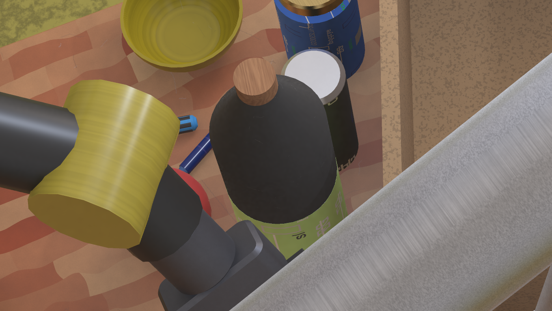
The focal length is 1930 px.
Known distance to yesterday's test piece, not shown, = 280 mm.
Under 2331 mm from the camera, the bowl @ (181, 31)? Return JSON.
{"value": true}

